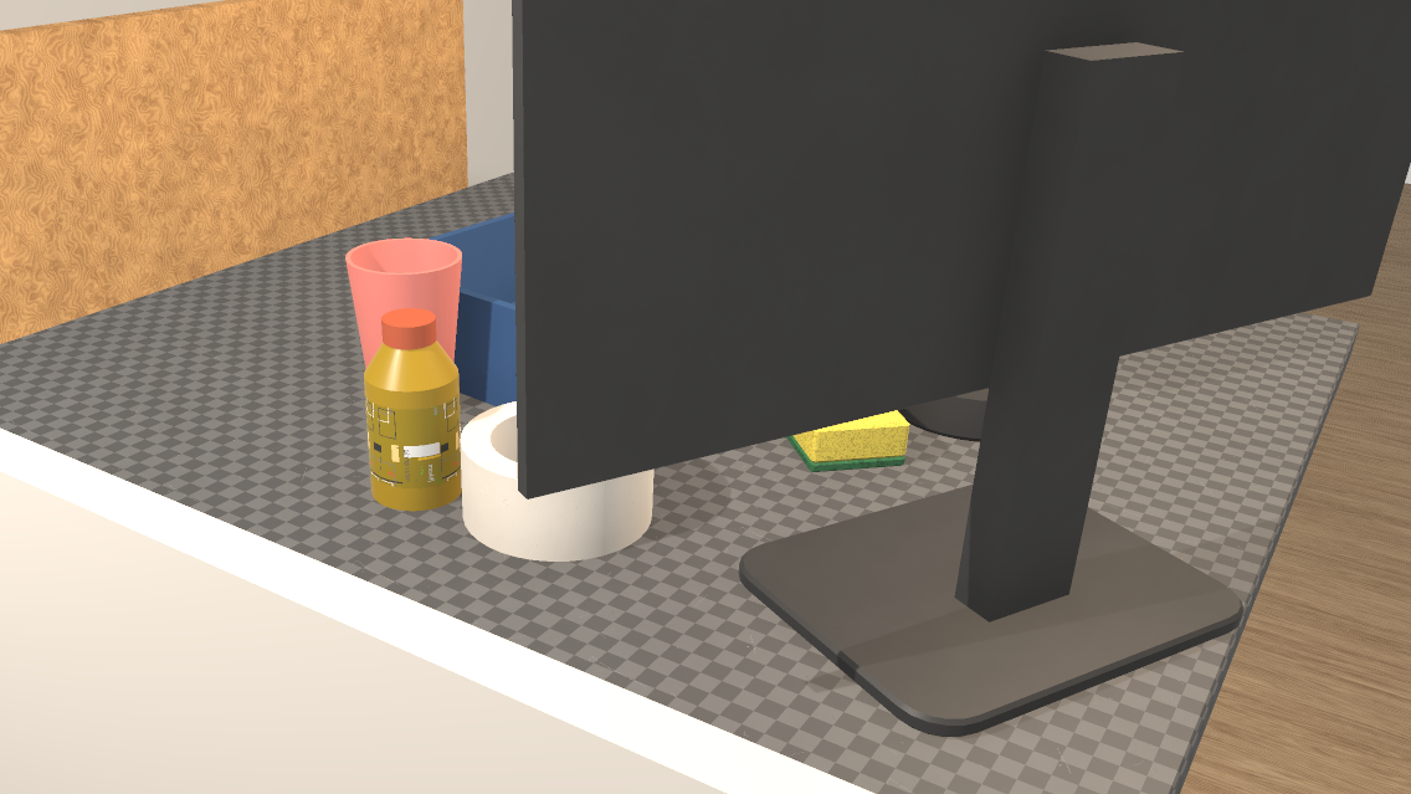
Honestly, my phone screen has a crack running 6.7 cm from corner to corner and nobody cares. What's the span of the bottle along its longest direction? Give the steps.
Depth: about 73.5 cm
Edge pixels: (408, 308), (416, 509)
Apparent size = sqrt((416 - 408)^2 + (509 - 308)^2) = 201 px
Focal length: about 1300 px
Physical size = depth * apparent size / focal length = 73.5 * 201 / 1300 = 11.4 cm
